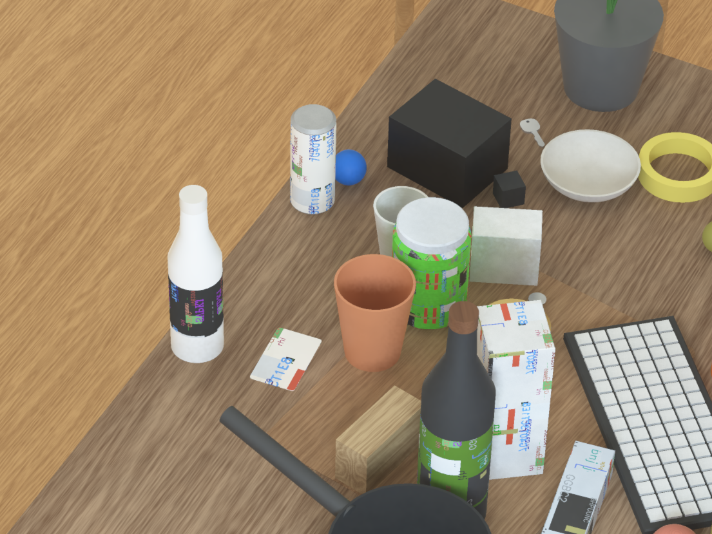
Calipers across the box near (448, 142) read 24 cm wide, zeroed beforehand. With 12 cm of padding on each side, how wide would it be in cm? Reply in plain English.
That would be 48 cm.
